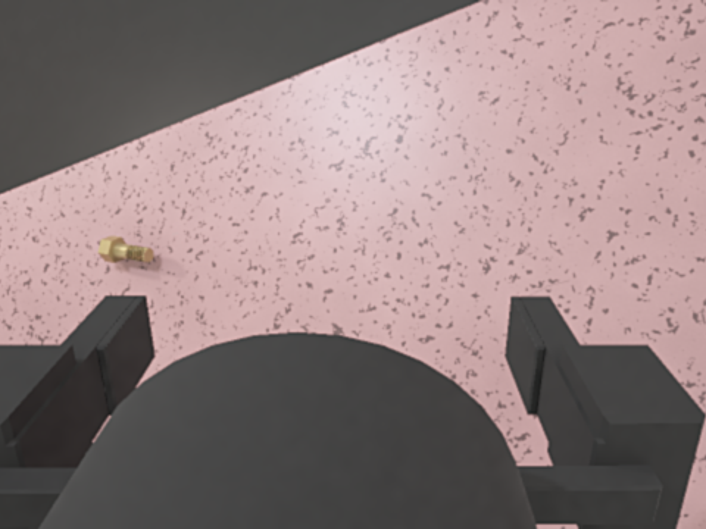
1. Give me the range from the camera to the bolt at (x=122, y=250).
32.5 centimeters.
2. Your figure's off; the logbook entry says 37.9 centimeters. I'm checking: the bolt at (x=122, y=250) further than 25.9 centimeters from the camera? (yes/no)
Yes.
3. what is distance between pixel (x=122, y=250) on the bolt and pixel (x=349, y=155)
15.1 centimeters.
